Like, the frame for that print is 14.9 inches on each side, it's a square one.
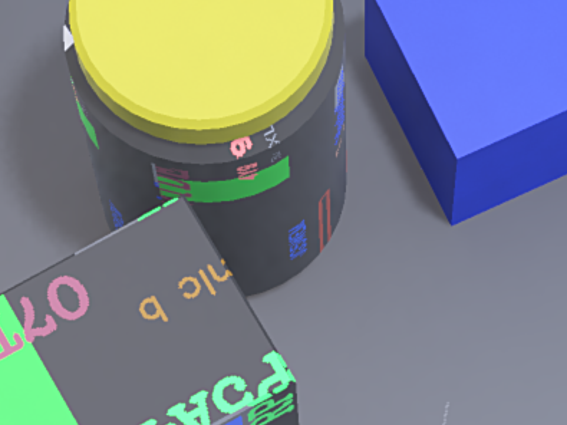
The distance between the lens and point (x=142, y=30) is 31.6 inches.
